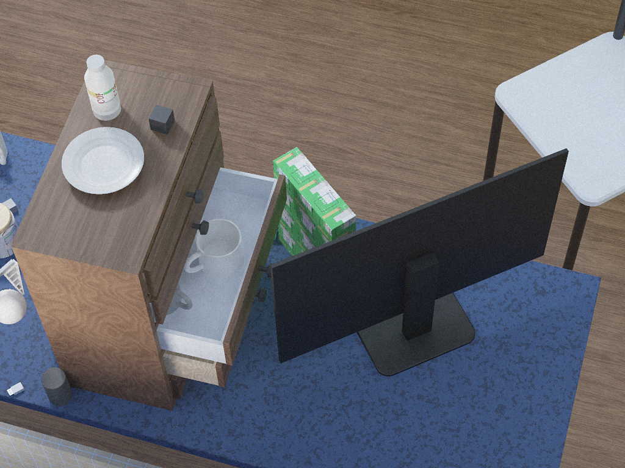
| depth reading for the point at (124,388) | 8.6 feet |
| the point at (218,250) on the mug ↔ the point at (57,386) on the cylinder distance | 1.4 feet |
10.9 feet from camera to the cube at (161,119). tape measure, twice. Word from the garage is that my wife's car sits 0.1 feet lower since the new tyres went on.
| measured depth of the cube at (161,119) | 10.9 feet |
